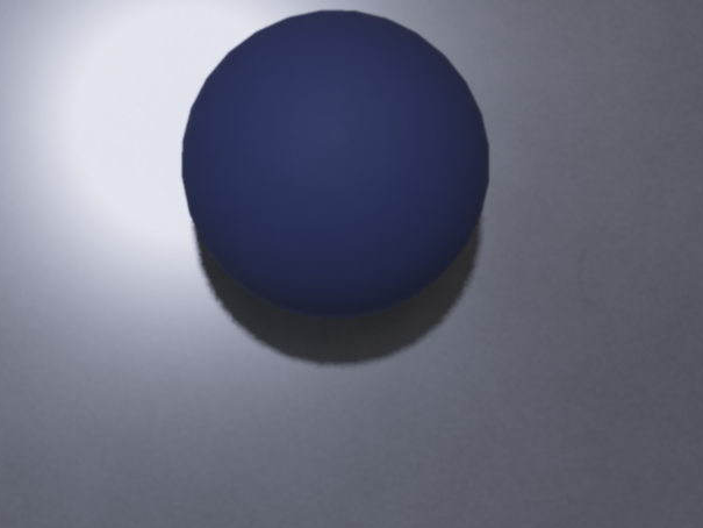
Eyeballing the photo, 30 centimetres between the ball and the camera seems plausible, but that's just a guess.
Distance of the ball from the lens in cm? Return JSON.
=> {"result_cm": 24}
